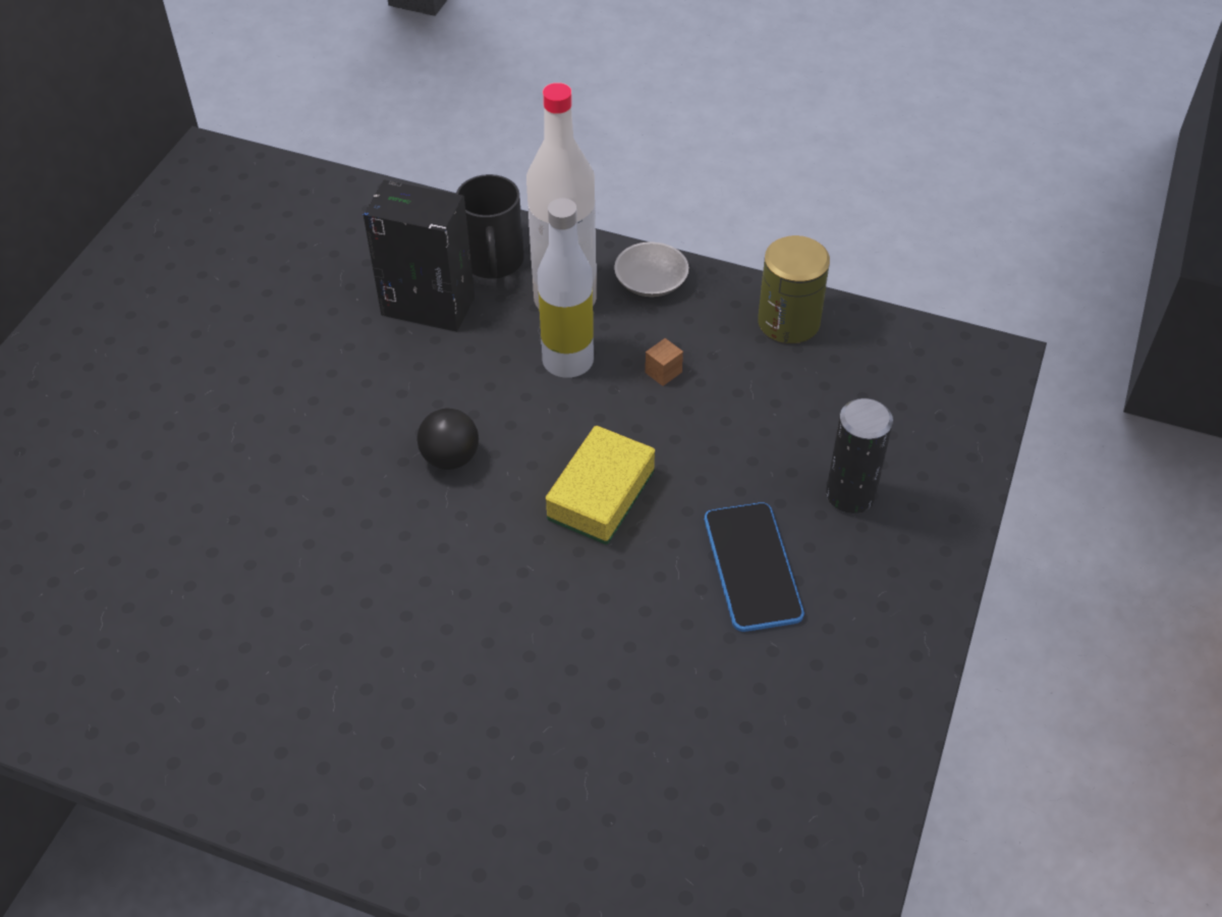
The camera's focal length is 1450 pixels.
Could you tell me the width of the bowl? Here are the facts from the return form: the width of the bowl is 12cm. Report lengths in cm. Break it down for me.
Real size = 12.0 cm (your figure)
So the width is 12.0 cm.
